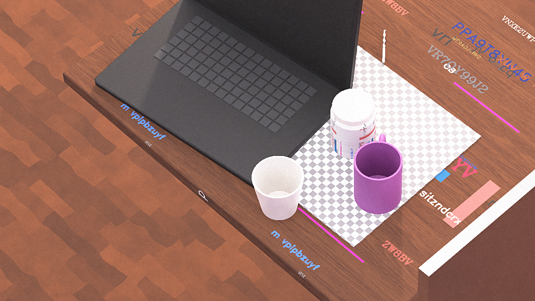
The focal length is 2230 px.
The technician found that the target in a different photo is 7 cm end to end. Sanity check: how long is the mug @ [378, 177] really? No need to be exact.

Maybe 12 cm.

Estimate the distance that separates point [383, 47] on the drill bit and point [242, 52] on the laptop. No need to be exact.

Roughly 24 cm.

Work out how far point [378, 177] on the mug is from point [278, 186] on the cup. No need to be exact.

The distance is about 16 cm.

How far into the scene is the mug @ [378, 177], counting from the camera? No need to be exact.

It's about 357 cm away.

